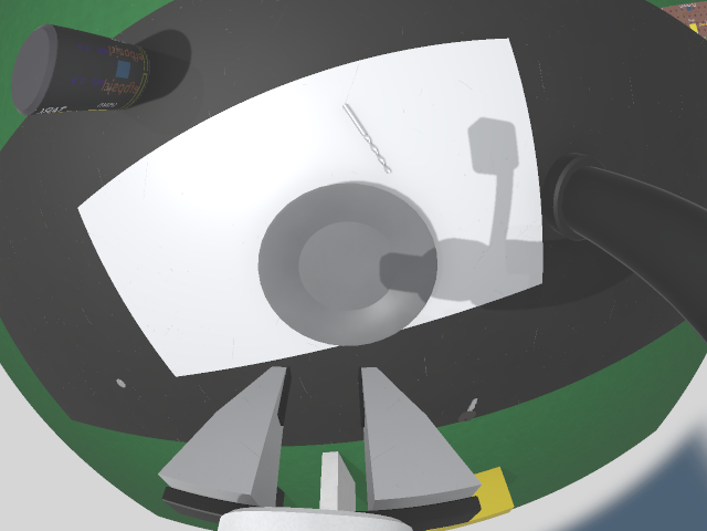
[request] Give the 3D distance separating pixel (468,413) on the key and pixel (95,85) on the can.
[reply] ~563 mm.
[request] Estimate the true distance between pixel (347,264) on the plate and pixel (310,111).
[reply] ~137 mm.
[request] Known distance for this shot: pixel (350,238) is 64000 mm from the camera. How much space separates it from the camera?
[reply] That 64000 mm doesn't fit this picture. I'd estimate 253 mm.
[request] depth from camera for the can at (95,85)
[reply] ~127 mm.
